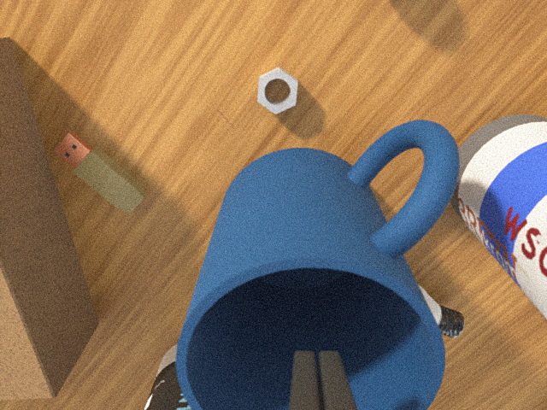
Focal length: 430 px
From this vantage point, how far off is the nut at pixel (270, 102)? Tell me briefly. The nut at pixel (270, 102) sits 181 mm from the camera.
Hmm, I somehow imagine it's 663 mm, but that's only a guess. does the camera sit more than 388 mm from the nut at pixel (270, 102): no
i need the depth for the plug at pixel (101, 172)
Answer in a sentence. The z-distance from the camera to the plug at pixel (101, 172) is 195 mm.
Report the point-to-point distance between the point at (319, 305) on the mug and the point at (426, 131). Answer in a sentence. A straight line from the point at (319, 305) on the mug to the point at (426, 131) would be 105 mm long.
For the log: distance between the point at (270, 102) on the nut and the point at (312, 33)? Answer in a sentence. The segment joining the point at (270, 102) on the nut and the point at (312, 33) has a length of 33 mm.
